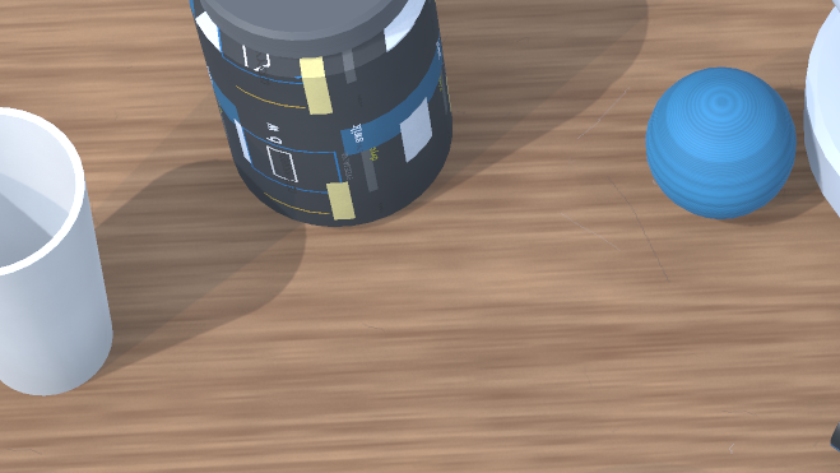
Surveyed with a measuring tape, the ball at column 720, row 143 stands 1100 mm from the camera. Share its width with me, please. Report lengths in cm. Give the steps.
Depth = 110.0 cm (as stated)
Edge pixels: (653, 176), (787, 109)
Span in the image = sqrt((787 - 653)^2 + (176 - 109)^2) = 150 px
Focal length: about 2850 px
Actual span = depth * span in the image / focal length = 110.0 * 150 / 2850 = 5.8 cm
